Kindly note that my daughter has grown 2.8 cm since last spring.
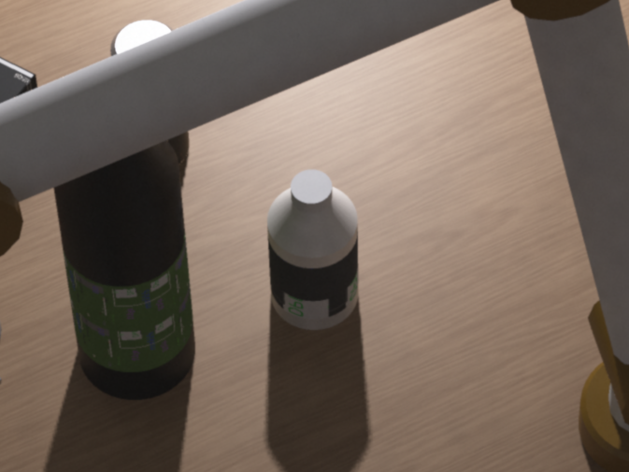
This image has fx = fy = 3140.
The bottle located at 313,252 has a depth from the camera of 229 cm.
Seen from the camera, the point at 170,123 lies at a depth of 181 cm.
